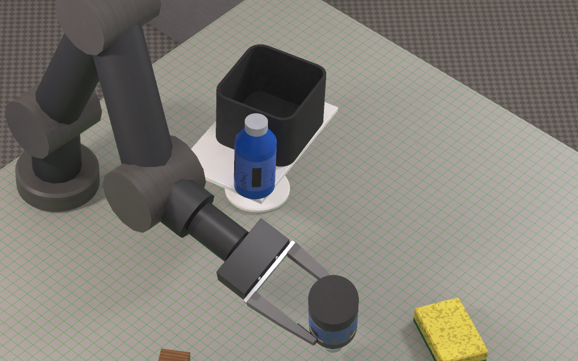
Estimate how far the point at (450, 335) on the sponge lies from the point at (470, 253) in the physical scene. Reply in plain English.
The distance from the point at (450, 335) on the sponge to the point at (470, 253) is 0.6 feet.
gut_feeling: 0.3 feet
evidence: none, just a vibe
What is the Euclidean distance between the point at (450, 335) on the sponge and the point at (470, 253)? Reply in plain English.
In the real scene, the point at (450, 335) on the sponge and the point at (470, 253) are separated by 0.6 feet, point to point.
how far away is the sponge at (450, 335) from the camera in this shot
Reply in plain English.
The distance from the camera to the sponge at (450, 335) is 8.6 feet.
